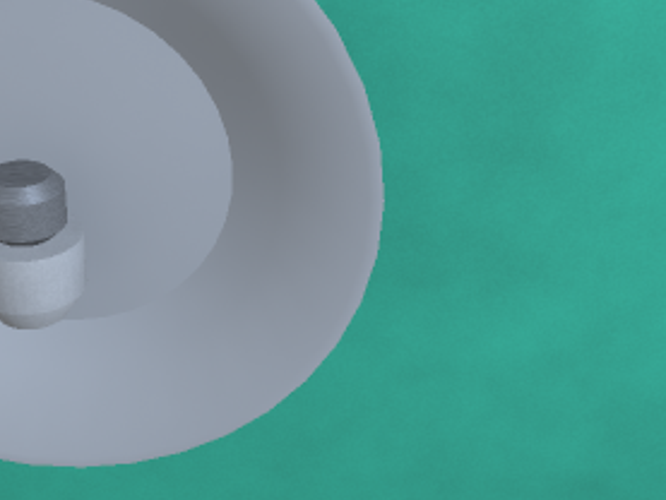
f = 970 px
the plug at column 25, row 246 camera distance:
199 mm
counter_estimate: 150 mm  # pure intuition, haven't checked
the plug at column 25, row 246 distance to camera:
199 mm
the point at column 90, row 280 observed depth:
226 mm
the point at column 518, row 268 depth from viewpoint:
233 mm
